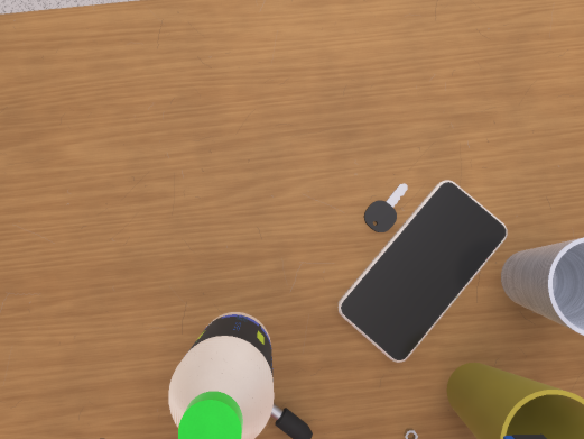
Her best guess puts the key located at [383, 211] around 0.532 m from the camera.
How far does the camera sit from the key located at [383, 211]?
Roughly 0.401 m from the viewpoint.
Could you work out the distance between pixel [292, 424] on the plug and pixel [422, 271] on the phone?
That's roughly 0.166 m.
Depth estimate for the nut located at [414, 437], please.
Close to 0.392 m.
